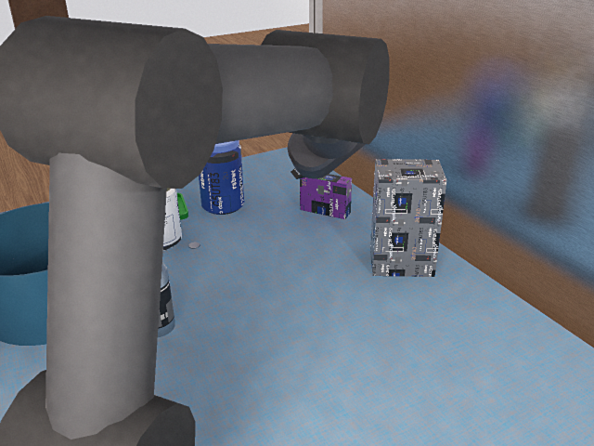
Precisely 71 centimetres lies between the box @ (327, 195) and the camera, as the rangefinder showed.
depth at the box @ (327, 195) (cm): 71
